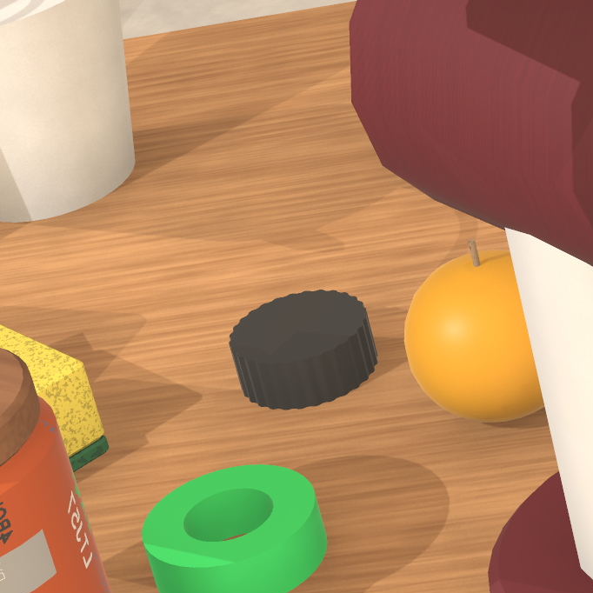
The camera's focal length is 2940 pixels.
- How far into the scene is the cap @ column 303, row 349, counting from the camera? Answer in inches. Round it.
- Approx. 43 inches.
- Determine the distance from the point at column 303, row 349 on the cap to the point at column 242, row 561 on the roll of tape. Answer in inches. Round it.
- Approx. 5 inches.
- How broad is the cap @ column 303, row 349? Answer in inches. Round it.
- Approx. 2 inches.
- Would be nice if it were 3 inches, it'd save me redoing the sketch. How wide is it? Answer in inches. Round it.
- Approx. 2 inches.
